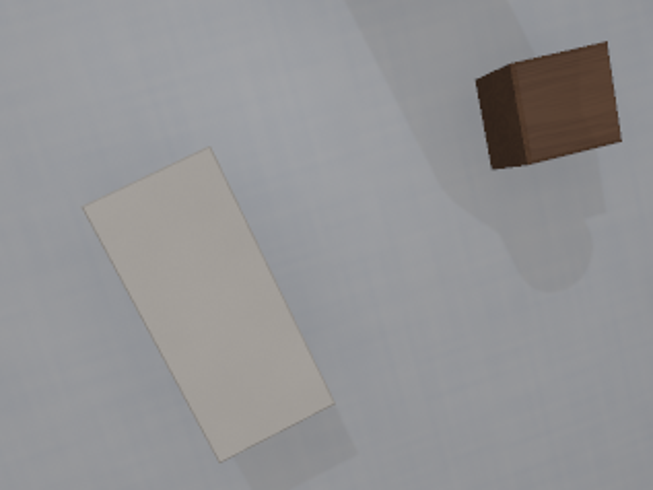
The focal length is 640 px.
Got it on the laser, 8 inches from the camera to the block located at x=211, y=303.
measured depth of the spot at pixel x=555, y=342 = 10.6 inches
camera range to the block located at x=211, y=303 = 8 inches
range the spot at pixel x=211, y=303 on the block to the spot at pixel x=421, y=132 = 4.2 inches
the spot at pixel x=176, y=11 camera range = 9.1 inches
